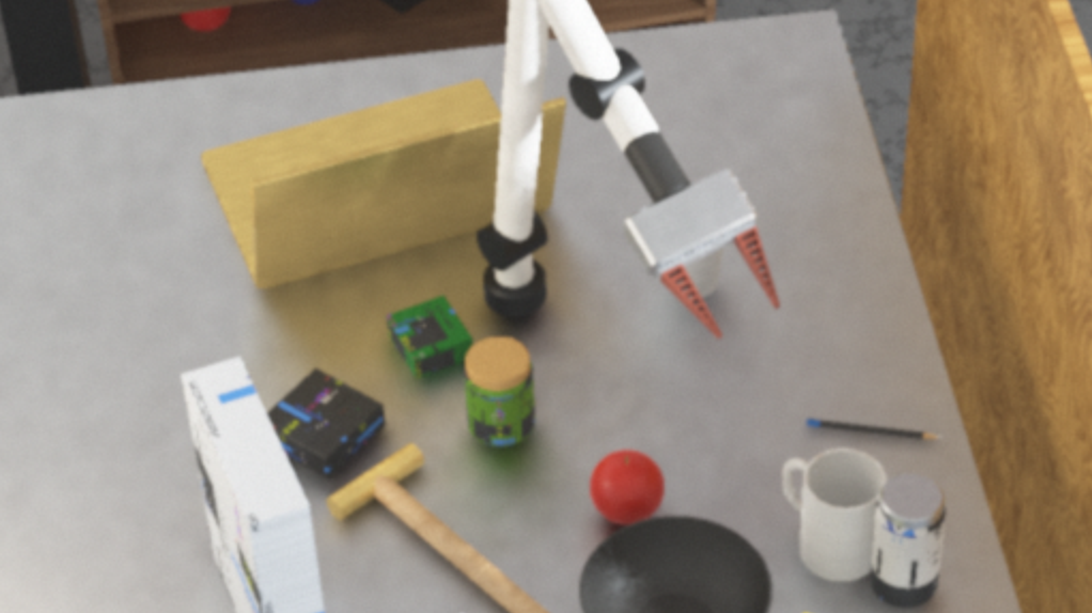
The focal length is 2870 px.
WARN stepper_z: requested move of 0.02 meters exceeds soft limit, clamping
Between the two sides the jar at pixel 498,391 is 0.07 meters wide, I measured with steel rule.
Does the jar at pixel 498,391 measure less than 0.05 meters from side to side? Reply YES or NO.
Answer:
NO.
